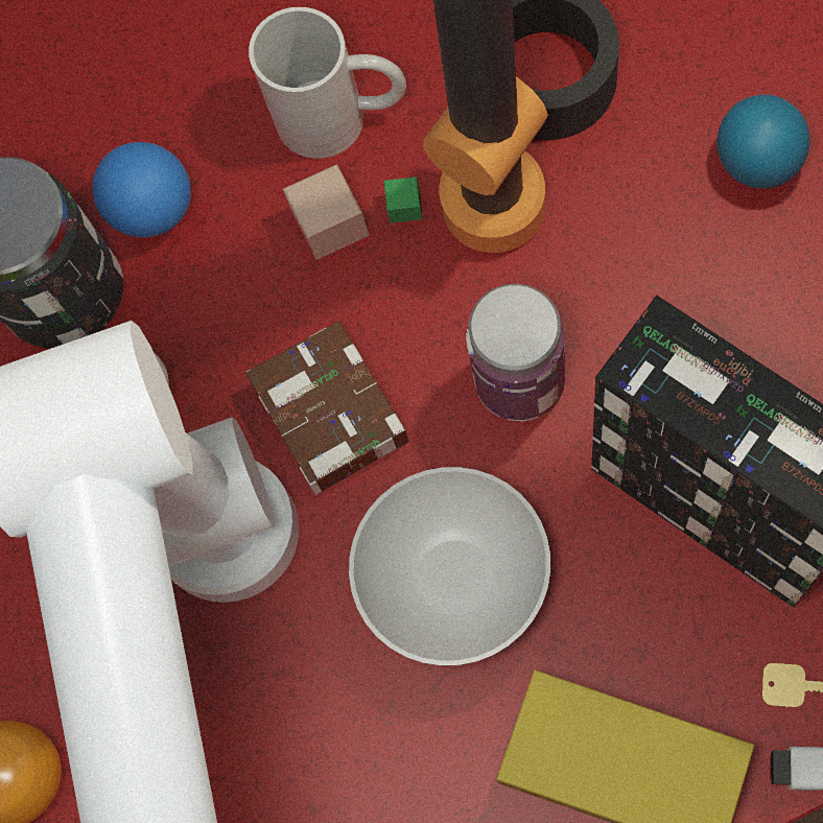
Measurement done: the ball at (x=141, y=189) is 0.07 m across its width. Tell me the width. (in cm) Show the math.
Physical size ≈ 7.0 cm (your figure)
No estimate is needed, so the answer is 7.0 cm.
